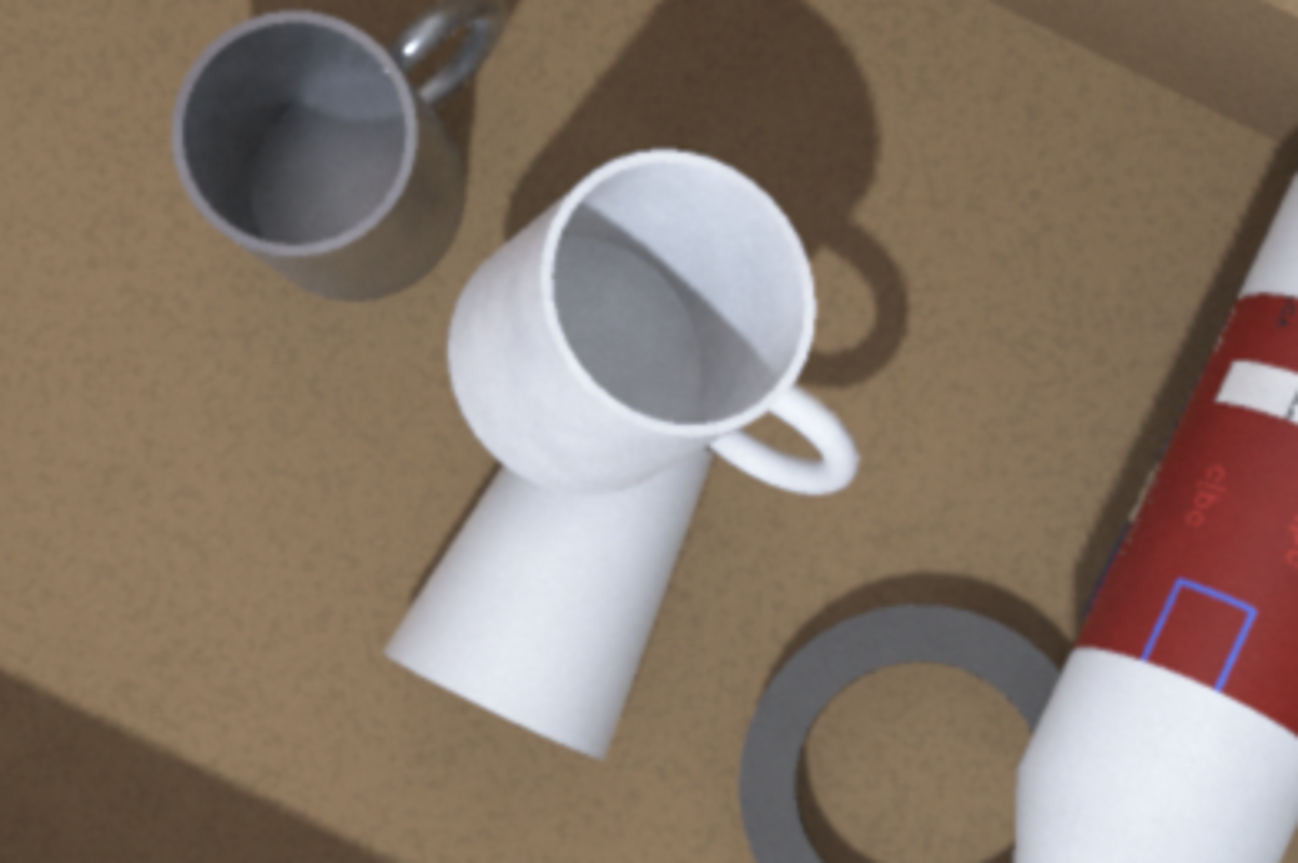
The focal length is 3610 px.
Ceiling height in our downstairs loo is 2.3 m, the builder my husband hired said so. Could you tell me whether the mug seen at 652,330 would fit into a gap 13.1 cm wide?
yep
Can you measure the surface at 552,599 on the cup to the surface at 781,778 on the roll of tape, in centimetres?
9.5
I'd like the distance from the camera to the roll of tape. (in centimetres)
109.8
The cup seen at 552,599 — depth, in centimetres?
105.4
